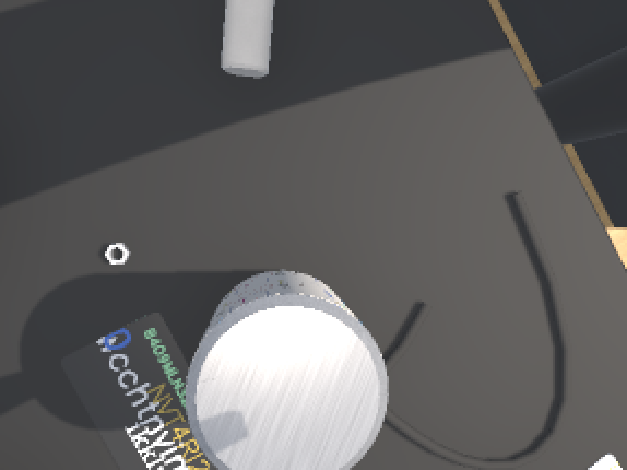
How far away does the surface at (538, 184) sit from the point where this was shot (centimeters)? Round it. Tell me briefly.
It's 36 centimetres away.

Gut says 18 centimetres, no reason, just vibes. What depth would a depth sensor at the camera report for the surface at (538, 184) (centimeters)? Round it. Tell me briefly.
I'd say 36 centimetres.

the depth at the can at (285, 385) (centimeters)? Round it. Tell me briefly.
Depth: 24 centimetres.

